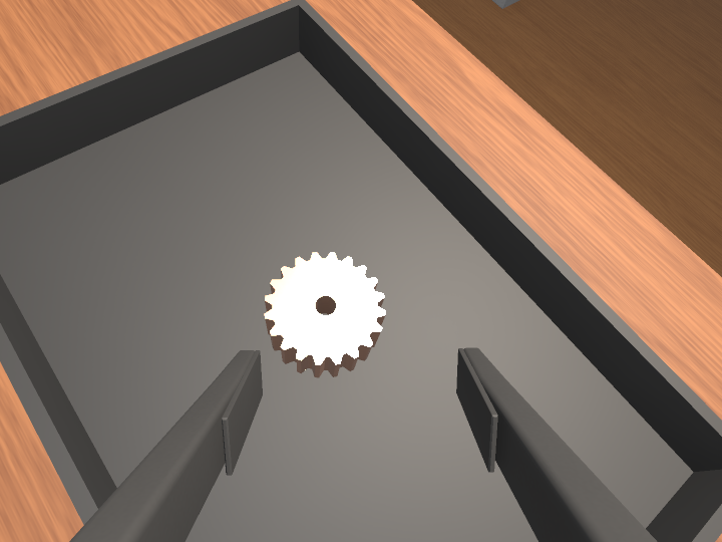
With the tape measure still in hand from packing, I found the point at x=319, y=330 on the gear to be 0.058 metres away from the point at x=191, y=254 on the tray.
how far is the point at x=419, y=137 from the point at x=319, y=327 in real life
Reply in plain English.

I get 0.082 metres.

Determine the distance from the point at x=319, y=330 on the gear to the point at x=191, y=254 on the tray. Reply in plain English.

Based on your figure, 0.058 metres.

